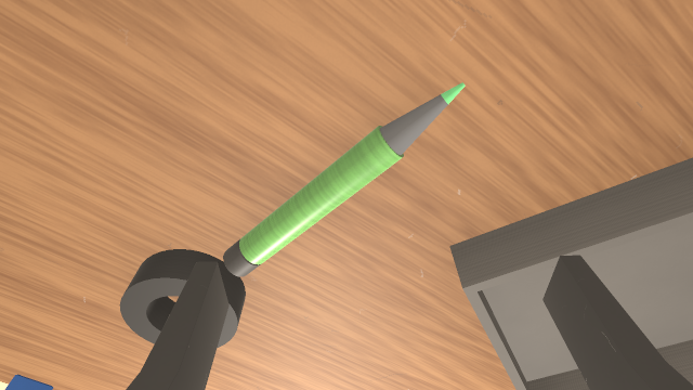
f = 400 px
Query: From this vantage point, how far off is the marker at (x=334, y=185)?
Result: approx. 15.8 centimetres
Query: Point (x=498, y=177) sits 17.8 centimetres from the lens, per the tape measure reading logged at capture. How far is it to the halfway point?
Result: 8.9 centimetres
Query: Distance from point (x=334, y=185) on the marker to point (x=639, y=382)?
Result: approx. 11.4 centimetres
